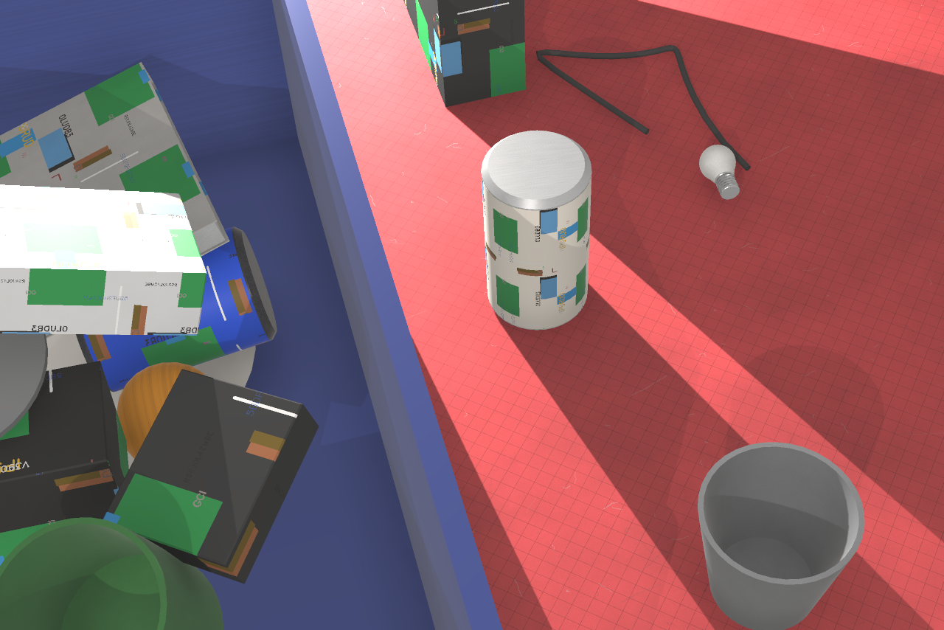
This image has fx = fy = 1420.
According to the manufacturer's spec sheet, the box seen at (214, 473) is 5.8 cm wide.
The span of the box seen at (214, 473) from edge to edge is 5.8 cm.
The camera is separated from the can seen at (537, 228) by 65 cm.
